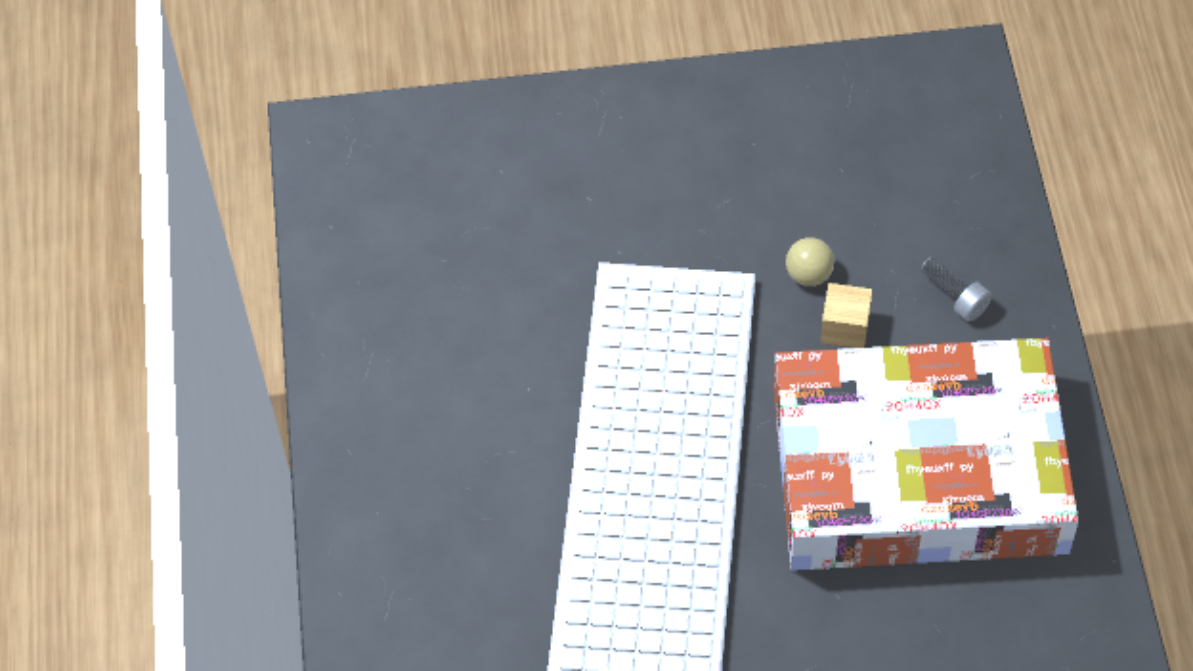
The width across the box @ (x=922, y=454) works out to 22 centimeters.
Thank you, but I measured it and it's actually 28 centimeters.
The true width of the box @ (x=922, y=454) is 28 centimeters.
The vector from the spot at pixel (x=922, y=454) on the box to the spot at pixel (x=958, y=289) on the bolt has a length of 23 centimeters.
